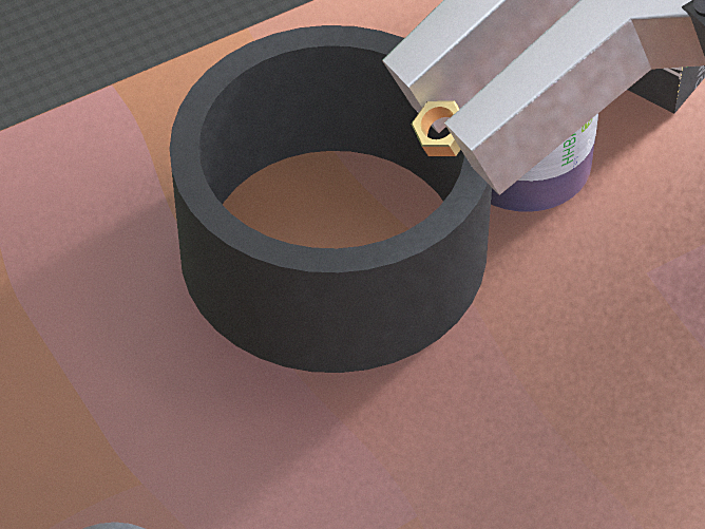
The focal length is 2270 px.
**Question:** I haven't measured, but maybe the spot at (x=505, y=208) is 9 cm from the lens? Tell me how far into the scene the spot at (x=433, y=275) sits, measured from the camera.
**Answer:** Around 63.7 cm.

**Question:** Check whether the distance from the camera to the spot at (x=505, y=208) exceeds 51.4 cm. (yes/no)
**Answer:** yes

